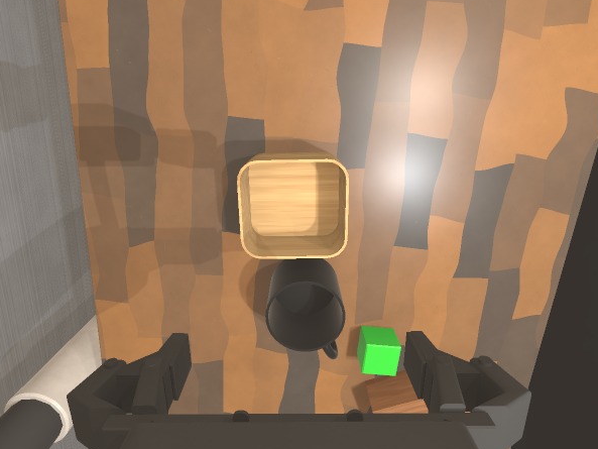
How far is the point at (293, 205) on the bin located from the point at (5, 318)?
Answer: 56.1 centimeters
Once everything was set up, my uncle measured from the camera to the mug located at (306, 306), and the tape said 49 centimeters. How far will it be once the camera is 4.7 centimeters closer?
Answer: 44.3 centimeters
